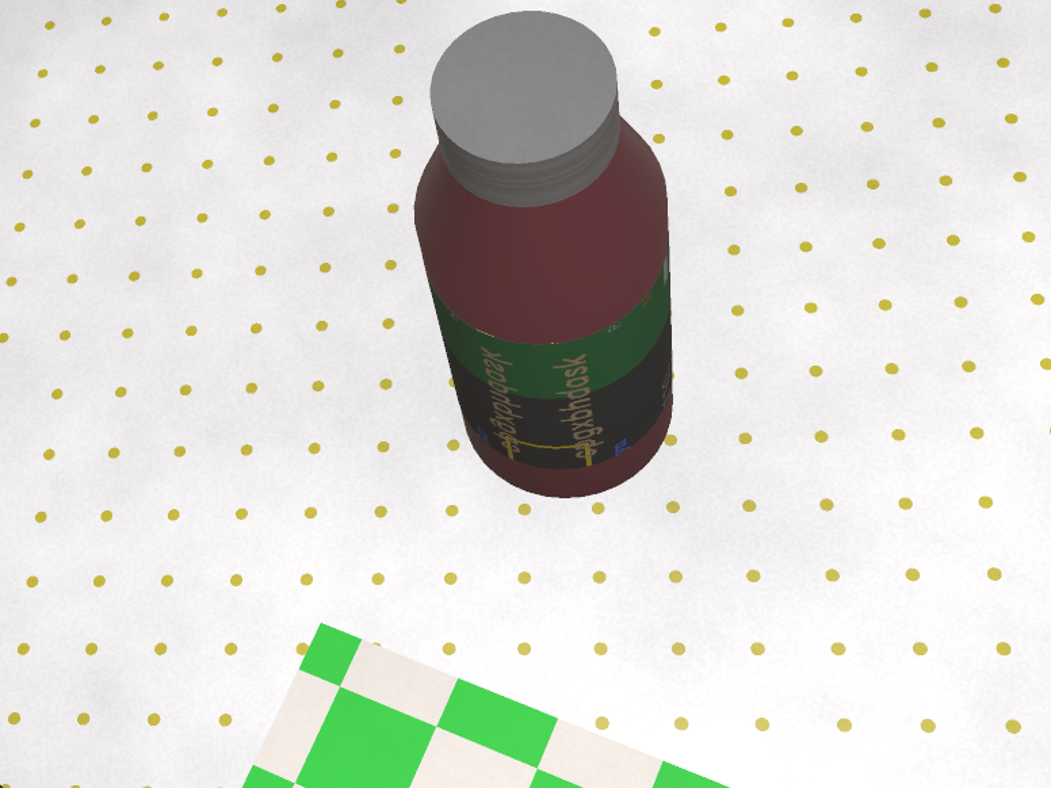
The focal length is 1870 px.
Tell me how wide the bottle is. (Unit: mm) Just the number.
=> 43
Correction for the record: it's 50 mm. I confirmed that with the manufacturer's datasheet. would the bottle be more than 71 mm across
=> No.
